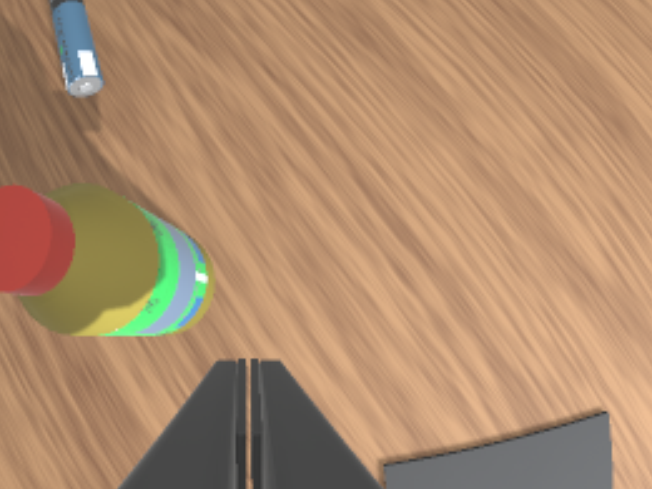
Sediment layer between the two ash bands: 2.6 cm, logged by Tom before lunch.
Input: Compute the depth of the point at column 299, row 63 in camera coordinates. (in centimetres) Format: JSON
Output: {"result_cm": 26.4}
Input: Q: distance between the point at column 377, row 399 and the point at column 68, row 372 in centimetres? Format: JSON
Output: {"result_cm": 15.3}
